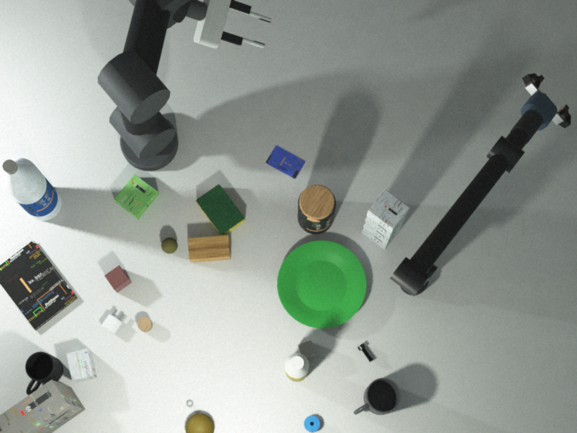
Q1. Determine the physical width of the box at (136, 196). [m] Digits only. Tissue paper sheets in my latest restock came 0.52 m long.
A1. 0.08

